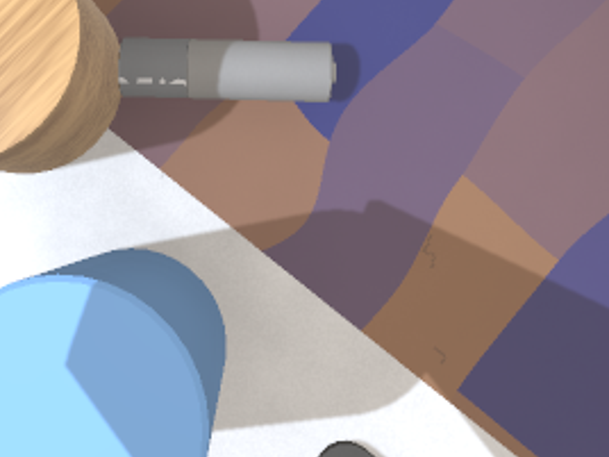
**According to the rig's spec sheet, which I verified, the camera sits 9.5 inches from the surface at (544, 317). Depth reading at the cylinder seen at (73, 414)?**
The depth is 5.8 inches.

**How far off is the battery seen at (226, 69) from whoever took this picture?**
The depth is 8.7 inches.

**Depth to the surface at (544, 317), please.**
The stated value is 9.5 inches.

